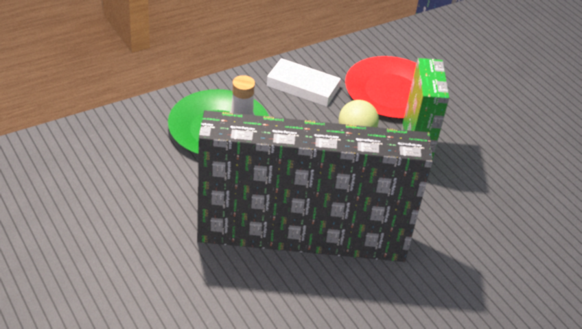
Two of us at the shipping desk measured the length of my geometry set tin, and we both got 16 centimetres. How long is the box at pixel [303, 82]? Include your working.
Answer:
Depth ~ 155.3 cm
Opposite edges: (271, 71), (335, 93)
Size in pixels = sqrt((335 - 271)**2 + (93 - 71)**2) = 68 px
Focal length ~ 880 px
True size = depth * size in pixels / focal length = 155.3 * 68 / 880 = 12.0 cm
